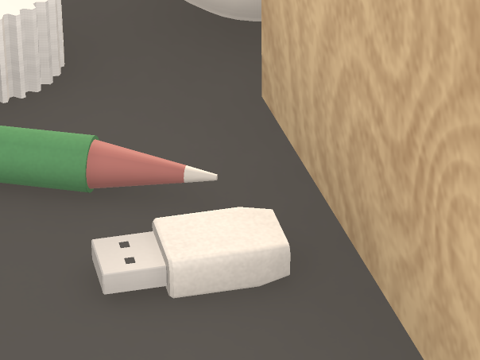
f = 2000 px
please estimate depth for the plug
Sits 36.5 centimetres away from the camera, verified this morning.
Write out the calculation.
Depth = 36.5 cm, as given
So the depth is 36.5 cm.
